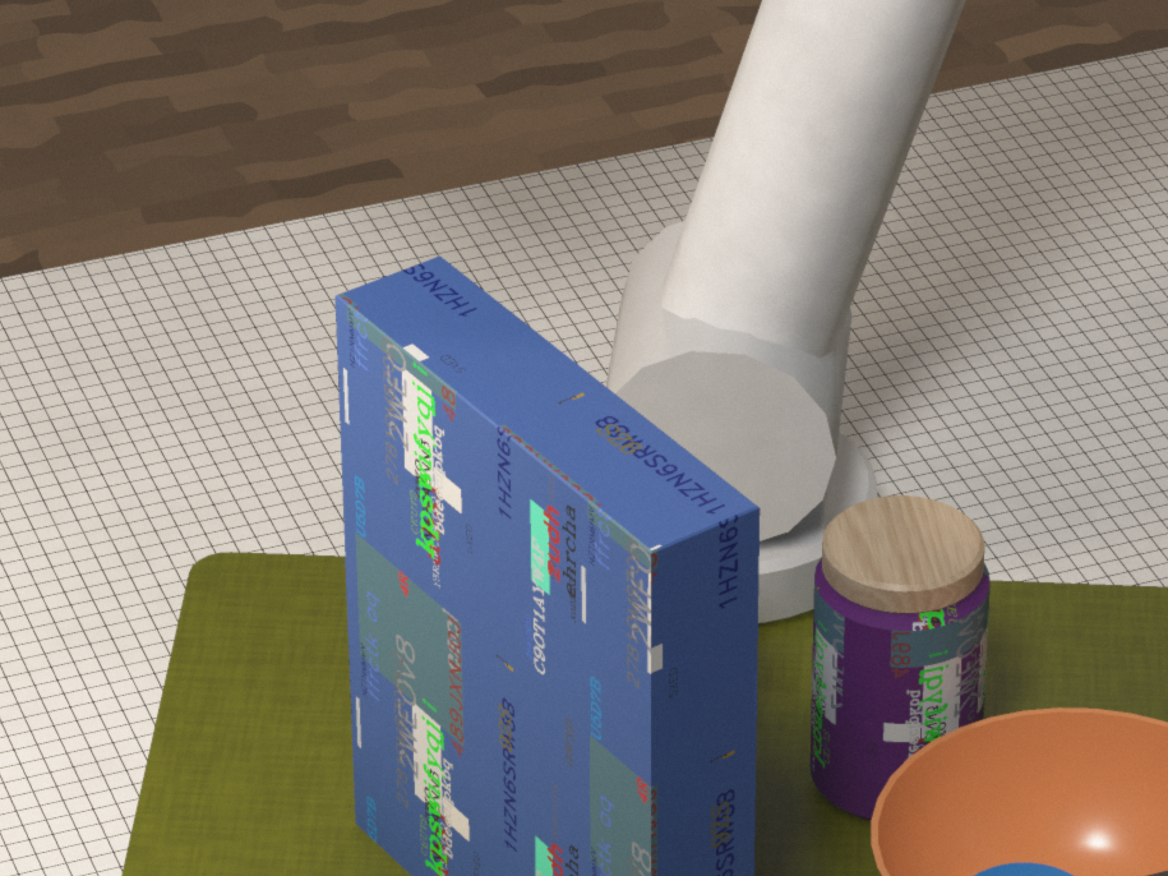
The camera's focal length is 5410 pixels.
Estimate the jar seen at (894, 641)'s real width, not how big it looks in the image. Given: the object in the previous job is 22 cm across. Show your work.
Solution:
Distance from the camera ≈ 227.0 cm
Edges: (814, 655), (986, 662)
Size in pixels = sqrt((986 - 814)^2 + (662 - 655)^2) = 172 px
Actual size = distance from the camera * size in pixels / focal length = 227.0 * 172 / 5410 = 7.2 cm
